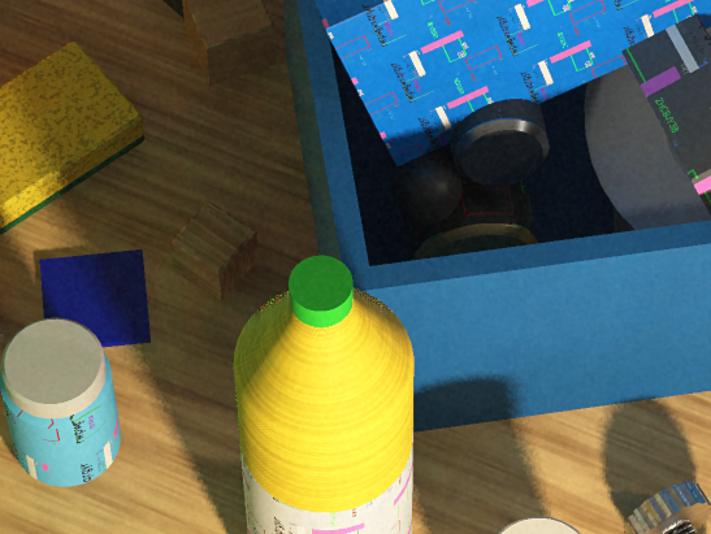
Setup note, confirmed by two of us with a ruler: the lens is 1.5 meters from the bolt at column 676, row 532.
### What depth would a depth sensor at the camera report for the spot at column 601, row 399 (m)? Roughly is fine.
1.6 meters from the camera.

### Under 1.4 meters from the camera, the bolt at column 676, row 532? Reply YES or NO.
NO

